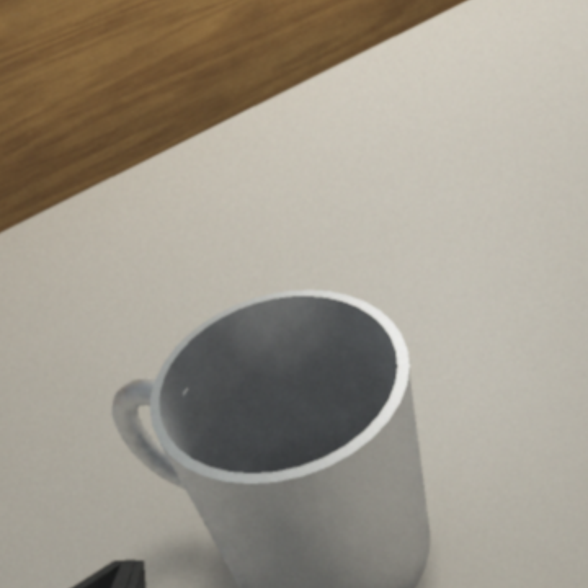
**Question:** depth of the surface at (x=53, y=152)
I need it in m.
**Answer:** About 0.632 m

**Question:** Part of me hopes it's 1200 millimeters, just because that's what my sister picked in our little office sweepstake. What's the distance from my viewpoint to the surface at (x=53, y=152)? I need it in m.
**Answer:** About 0.632 m

